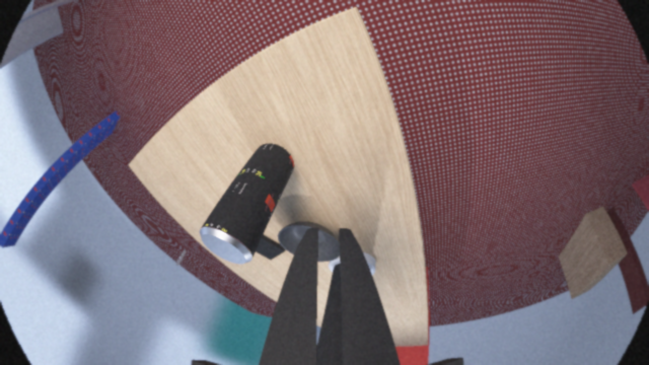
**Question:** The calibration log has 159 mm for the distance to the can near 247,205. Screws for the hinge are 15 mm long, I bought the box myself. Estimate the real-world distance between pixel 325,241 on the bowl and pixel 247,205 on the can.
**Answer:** It comes to 190 mm.

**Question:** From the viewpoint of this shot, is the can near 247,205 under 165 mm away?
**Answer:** Yes.

